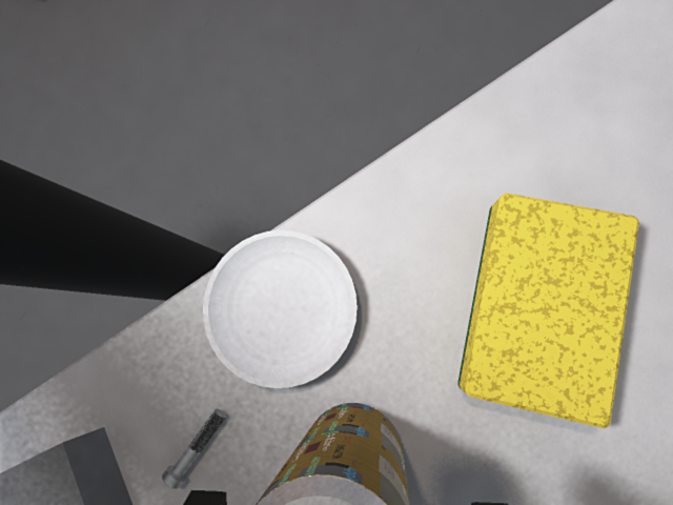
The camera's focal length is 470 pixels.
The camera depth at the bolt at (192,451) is 0.258 meters.
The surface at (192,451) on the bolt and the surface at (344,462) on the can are 0.142 meters apart.
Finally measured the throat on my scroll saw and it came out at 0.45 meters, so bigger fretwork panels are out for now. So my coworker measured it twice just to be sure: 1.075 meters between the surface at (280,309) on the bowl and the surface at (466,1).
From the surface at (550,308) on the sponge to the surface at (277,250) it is 0.148 meters.
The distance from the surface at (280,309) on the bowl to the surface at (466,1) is 1.075 meters.
